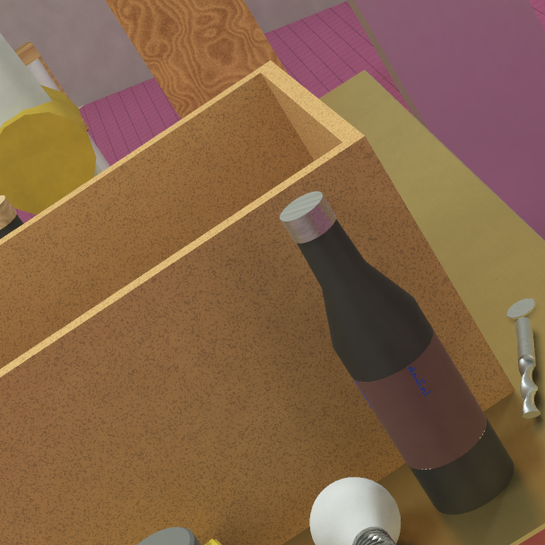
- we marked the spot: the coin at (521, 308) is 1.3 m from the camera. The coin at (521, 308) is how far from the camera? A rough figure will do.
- 1.3 m
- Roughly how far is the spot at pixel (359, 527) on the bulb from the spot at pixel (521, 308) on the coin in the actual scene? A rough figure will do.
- 0.28 m
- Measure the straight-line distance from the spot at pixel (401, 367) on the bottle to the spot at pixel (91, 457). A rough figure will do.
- 0.22 m
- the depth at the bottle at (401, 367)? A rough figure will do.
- 1.07 m
